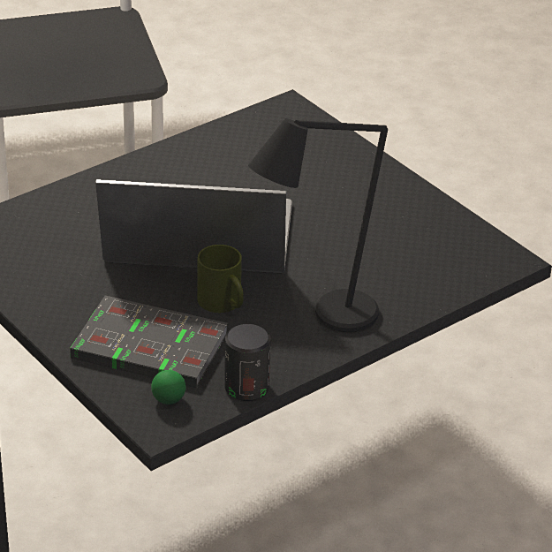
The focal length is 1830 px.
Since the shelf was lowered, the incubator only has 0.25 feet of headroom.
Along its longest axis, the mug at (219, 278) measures 0.4 feet.
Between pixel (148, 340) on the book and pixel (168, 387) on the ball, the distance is 0.5 feet.
